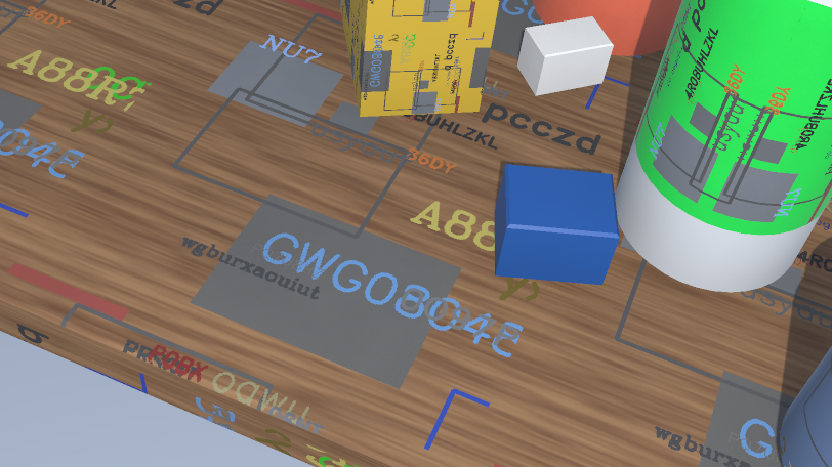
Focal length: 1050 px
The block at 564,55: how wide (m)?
0.034 m

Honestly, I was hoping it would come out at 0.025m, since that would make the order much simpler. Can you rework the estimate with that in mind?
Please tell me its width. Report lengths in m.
0.034 m

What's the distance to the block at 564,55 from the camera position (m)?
0.517 m

